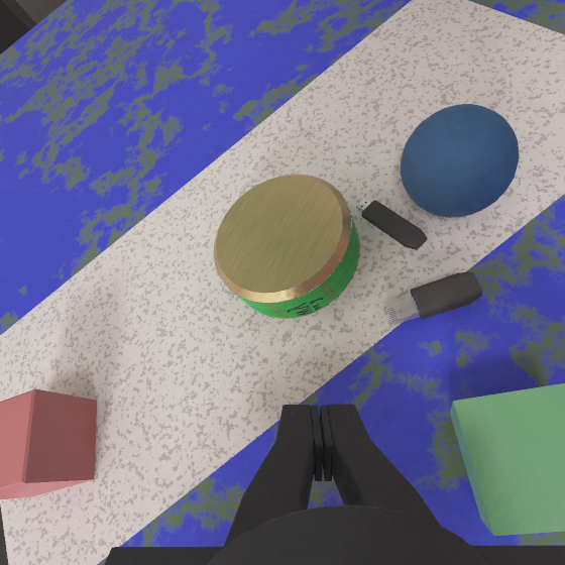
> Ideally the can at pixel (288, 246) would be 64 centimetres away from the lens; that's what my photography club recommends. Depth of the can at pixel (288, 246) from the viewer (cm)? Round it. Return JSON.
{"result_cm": 21}
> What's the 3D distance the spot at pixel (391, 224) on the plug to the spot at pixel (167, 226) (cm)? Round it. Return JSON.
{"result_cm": 17}
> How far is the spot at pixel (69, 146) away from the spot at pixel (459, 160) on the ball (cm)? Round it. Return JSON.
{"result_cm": 39}
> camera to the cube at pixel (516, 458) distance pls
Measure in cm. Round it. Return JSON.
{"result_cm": 13}
